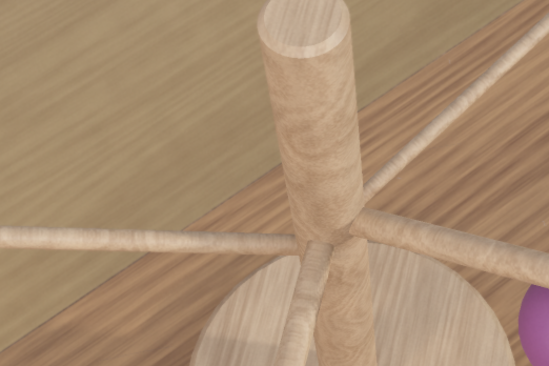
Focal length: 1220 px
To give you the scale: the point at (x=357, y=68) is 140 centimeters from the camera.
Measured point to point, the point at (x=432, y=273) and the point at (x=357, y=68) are 88.4 centimeters apart.
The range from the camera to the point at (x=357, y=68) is 140 centimeters.
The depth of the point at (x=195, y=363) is 52.3 centimeters.
